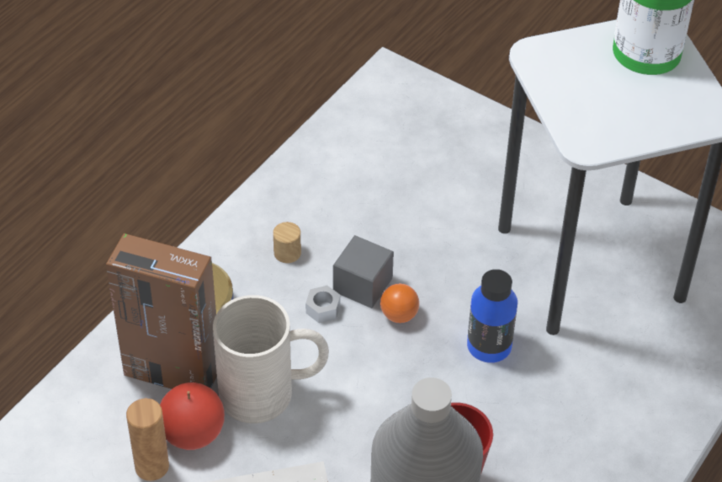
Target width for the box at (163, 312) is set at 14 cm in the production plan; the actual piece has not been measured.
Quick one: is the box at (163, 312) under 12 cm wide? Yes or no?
Yes
